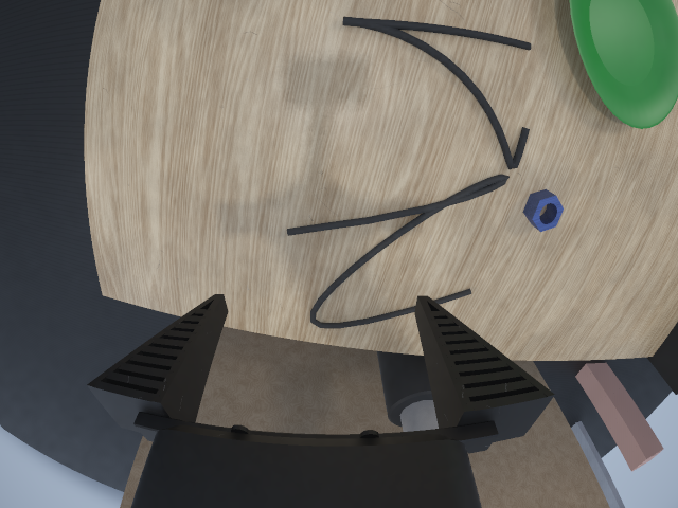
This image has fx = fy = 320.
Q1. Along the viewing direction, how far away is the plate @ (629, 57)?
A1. 167 mm

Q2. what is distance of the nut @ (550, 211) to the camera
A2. 245 mm

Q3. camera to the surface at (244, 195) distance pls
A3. 241 mm

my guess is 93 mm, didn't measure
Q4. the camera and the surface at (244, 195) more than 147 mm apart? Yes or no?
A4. yes

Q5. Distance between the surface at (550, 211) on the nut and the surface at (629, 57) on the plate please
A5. 188 mm

